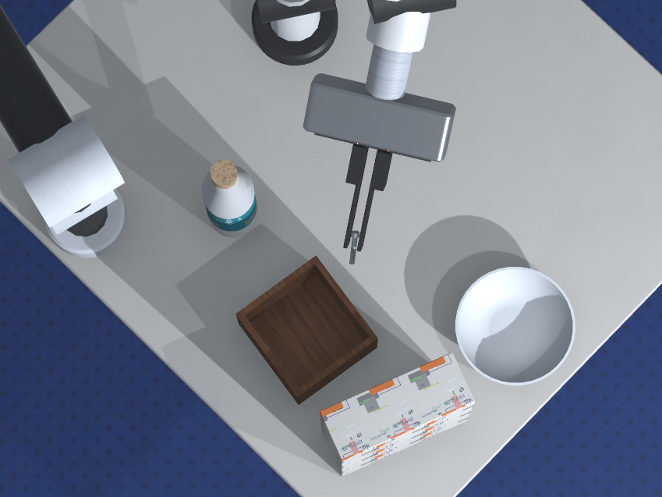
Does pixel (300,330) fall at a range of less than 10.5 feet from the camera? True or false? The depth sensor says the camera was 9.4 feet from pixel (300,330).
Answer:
True.
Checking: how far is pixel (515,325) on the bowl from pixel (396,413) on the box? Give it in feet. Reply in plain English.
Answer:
The straight-line distance between pixel (515,325) on the bowl and pixel (396,413) on the box is 0.9 feet.
